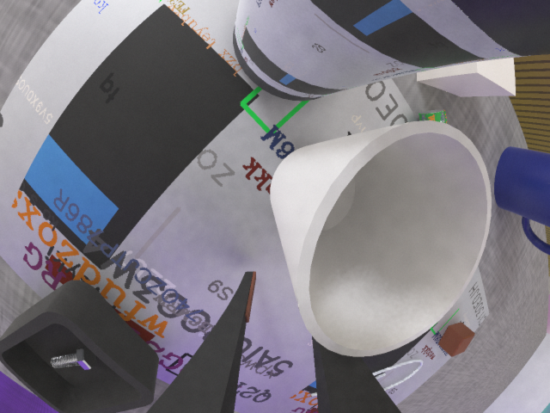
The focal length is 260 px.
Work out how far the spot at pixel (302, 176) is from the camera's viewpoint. roughly 7.7 cm
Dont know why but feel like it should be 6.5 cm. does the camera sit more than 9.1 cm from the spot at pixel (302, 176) no
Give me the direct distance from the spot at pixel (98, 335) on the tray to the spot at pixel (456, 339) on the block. roughly 31.8 cm
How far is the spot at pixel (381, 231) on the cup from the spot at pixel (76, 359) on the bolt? roughly 21.1 cm
